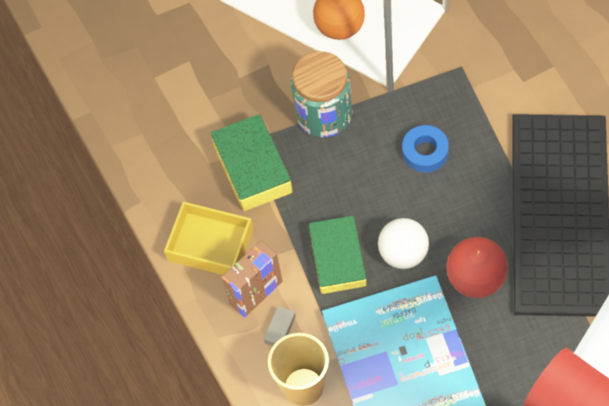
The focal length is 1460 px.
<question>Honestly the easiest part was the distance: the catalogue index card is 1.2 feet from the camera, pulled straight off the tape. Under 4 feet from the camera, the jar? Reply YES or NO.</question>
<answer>NO</answer>
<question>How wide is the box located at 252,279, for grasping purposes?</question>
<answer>0.3 feet</answer>
